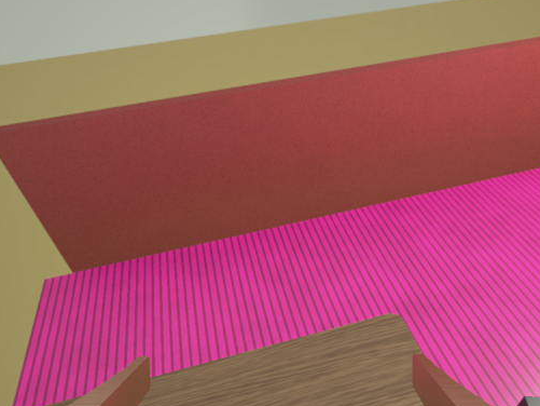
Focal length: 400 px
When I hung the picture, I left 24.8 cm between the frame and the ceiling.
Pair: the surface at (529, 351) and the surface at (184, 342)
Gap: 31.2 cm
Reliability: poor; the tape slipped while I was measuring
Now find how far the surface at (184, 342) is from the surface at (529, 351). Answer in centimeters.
41.2 cm

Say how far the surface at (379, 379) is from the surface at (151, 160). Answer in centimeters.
45.6 cm

